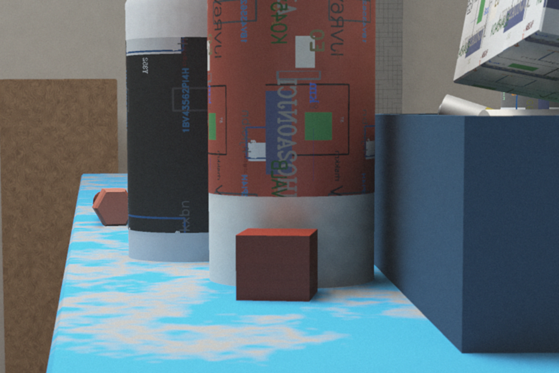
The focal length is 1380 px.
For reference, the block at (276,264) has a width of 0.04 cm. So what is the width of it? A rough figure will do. About 0.04 metres, going by the photo. Is 0.04 cm a typo?
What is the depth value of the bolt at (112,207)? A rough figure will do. 0.93 metres.
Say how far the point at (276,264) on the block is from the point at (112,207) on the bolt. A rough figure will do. 0.39 metres.
